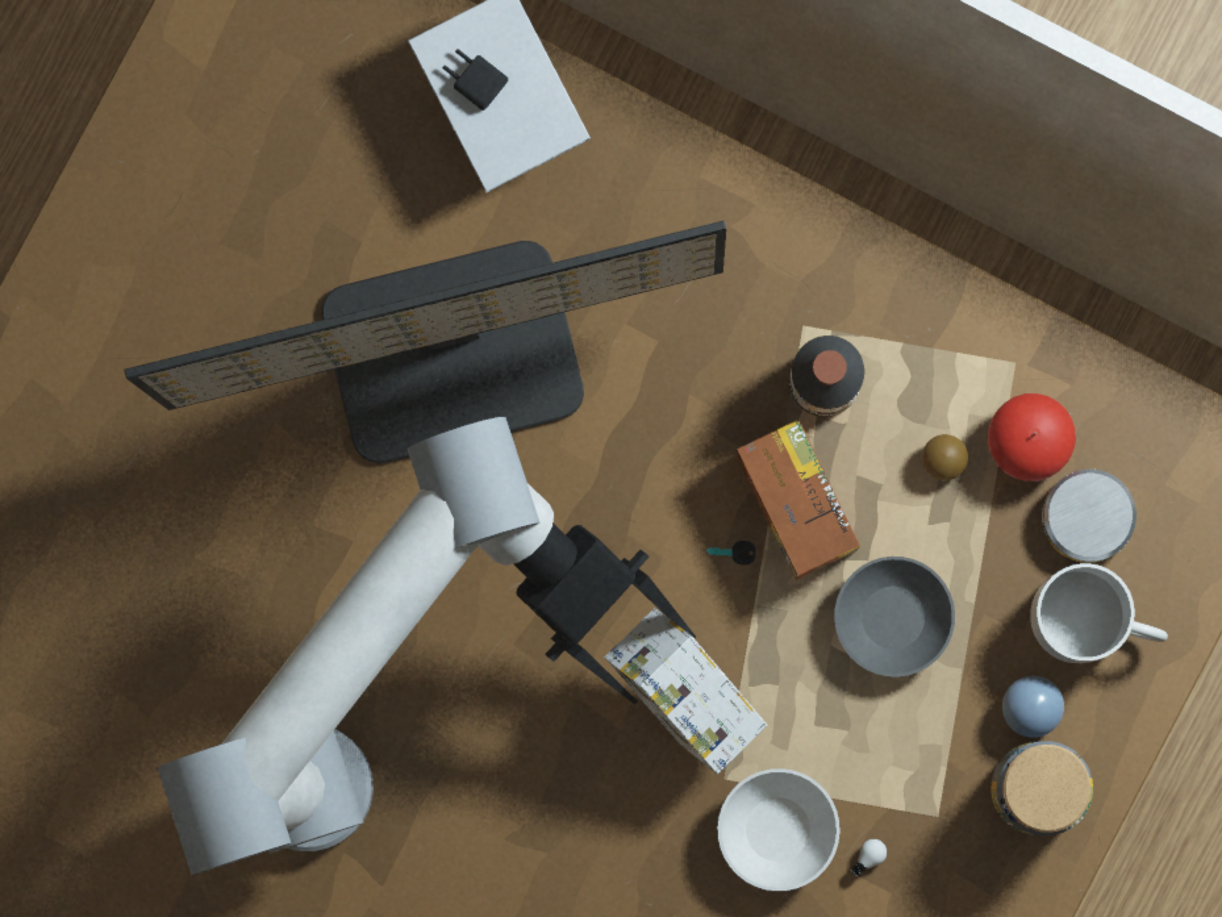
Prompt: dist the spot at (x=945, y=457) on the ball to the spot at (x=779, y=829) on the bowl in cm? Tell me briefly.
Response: ~38 centimetres

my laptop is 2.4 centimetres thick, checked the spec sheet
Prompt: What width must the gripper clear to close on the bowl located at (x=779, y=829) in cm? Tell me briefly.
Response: It's about 11 centimetres across.

